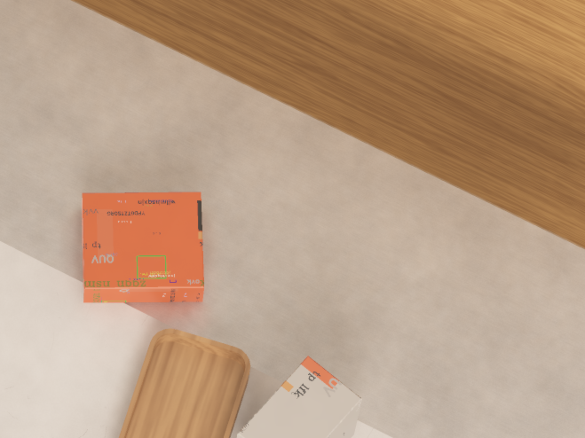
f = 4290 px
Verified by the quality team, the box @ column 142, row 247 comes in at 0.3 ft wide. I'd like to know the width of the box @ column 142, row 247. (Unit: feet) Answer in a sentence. The span of the box @ column 142, row 247 from edge to edge is 0.3 ft.
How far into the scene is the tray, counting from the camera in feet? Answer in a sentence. Along the camera's viewing axis, the tray is 10.6 ft out.
